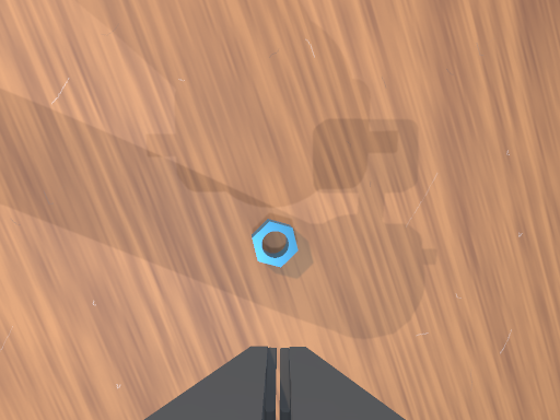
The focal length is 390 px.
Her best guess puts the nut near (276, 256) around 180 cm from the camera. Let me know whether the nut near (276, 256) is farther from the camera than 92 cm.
No
